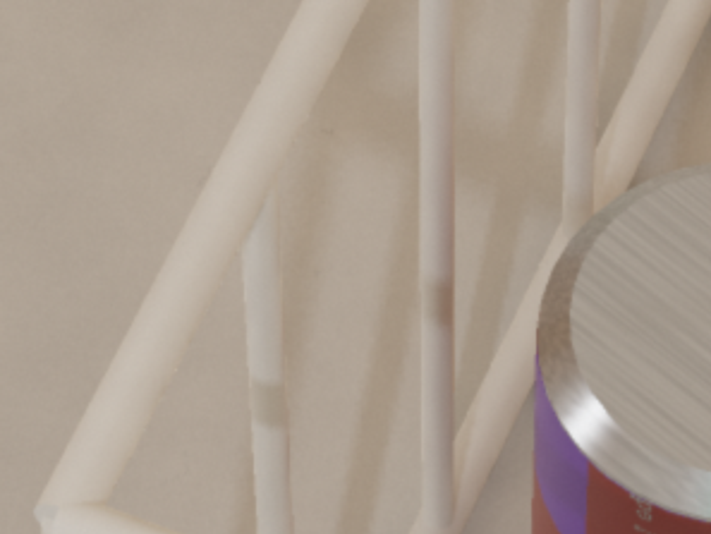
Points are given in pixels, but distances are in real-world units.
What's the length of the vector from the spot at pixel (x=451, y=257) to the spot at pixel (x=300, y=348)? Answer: 91mm.
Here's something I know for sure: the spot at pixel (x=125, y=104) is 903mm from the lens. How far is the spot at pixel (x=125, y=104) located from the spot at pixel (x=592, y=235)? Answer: 185mm.
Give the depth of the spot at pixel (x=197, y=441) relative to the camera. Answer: 870mm.
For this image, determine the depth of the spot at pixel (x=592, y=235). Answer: 731mm.
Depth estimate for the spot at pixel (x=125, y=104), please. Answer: 903mm.
